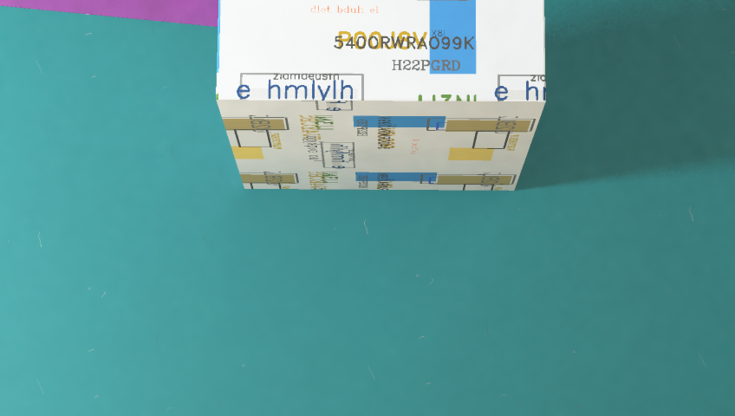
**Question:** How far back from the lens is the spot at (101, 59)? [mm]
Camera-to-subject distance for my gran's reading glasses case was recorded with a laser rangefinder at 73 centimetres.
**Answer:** 1184mm.

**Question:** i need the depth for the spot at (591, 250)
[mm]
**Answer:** 1157mm.

